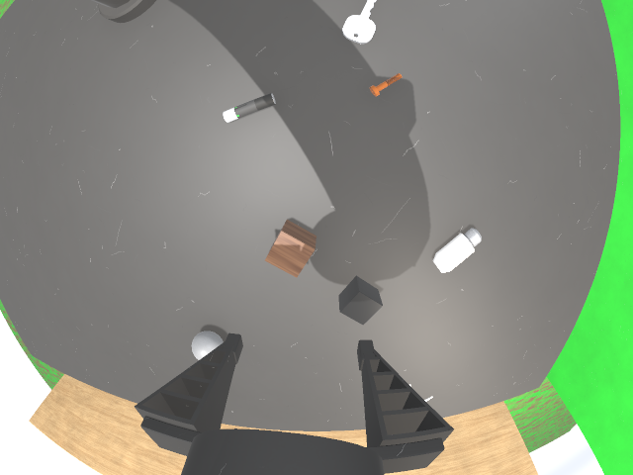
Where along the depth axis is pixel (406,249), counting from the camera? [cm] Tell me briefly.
24.1 centimeters from the camera.
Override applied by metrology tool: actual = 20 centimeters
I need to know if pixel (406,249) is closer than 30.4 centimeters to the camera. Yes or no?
Yes
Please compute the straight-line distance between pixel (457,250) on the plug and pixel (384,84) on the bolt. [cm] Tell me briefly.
Straight line: 13.1 centimeters.
